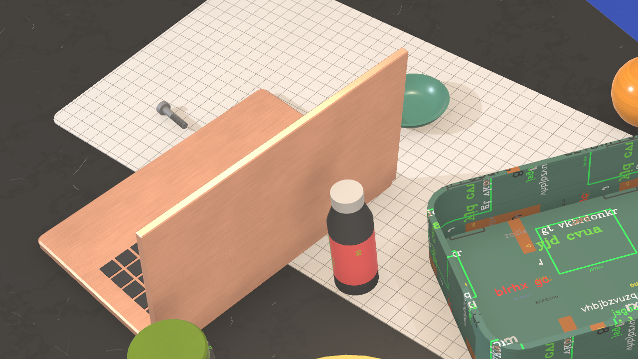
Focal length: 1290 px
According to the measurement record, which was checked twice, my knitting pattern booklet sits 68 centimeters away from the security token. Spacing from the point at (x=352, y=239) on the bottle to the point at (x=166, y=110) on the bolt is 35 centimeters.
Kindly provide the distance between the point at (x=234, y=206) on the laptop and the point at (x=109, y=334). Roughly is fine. About 21 centimeters
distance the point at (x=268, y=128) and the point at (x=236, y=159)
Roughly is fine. About 6 centimeters
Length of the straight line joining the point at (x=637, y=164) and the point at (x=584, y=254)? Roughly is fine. About 11 centimeters
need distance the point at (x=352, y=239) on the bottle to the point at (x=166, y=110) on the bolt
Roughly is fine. 35 centimeters
